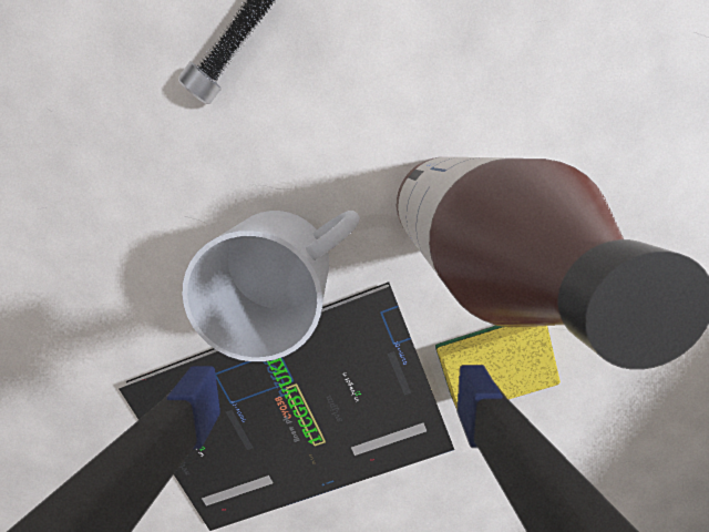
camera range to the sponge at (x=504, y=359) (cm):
32
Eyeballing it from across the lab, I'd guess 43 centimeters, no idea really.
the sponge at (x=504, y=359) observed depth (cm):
32
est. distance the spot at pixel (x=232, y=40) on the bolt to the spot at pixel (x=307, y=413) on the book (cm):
29
